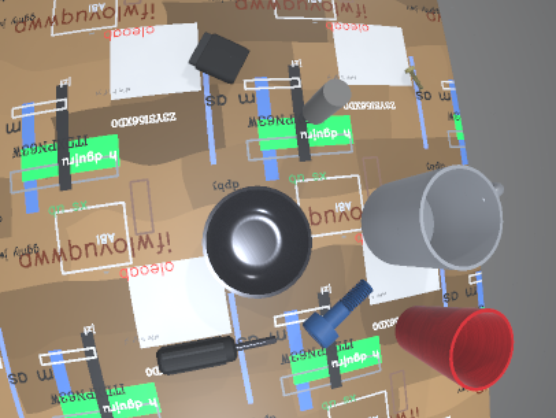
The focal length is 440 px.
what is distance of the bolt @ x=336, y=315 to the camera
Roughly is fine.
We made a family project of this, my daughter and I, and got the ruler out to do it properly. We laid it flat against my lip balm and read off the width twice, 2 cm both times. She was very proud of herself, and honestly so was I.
The camera sees the bolt @ x=336, y=315 at a depth of 36 cm.

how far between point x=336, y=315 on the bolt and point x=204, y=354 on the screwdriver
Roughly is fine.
The segment joining point x=336, y=315 on the bolt and point x=204, y=354 on the screwdriver has a length of 12 cm.

